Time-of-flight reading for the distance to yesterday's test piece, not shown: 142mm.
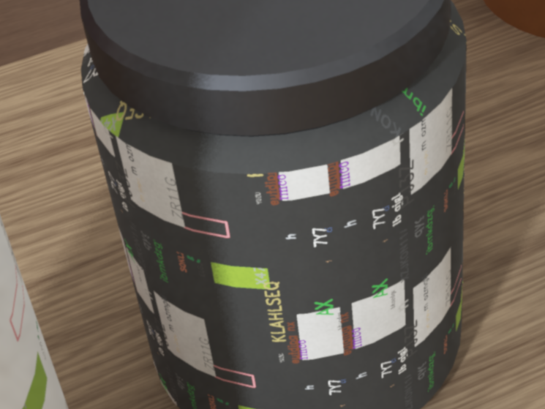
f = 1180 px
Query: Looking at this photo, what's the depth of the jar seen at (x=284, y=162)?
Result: 231mm
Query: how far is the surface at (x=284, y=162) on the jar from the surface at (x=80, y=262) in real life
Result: 146mm
